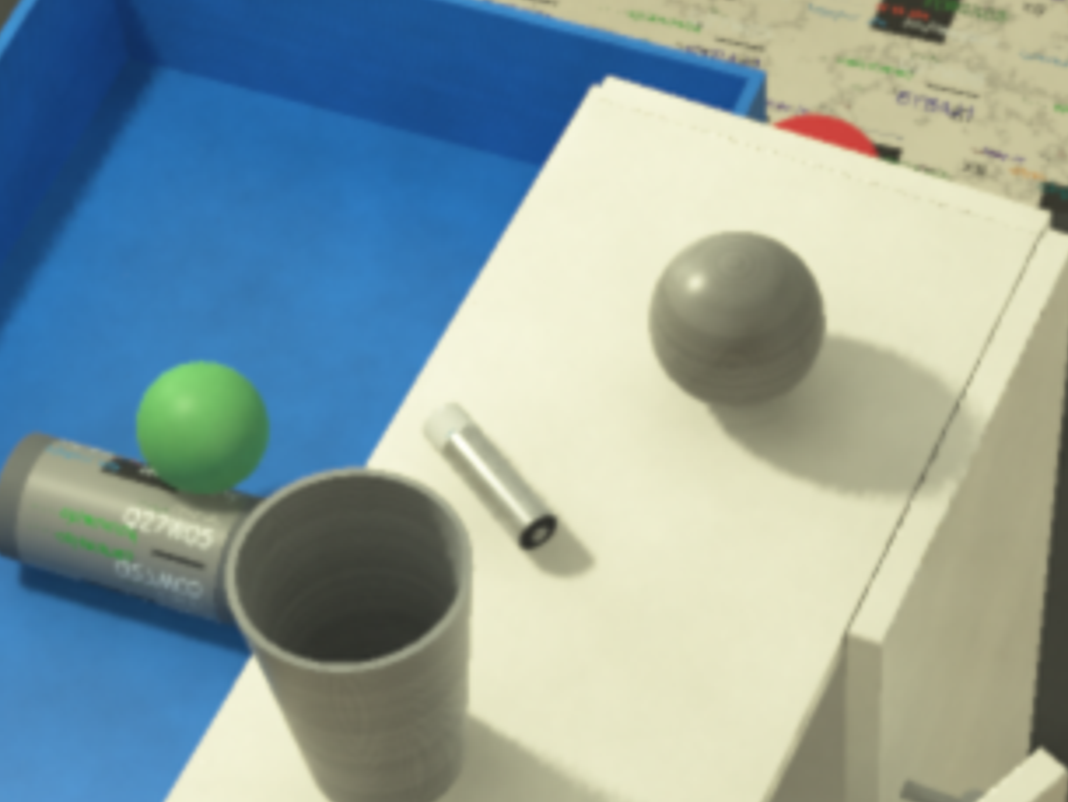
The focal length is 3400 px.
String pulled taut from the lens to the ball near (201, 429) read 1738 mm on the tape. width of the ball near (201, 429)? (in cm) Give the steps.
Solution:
Depth ≈ 173.8 cm (your figure)
Edge pixels: (138, 427), (267, 427)
Size in pixels = 267 - 138 = 129 px
Physical size = depth · size in pixels / focal length = 173.8 · 129 / 3400 = 6.6 cm
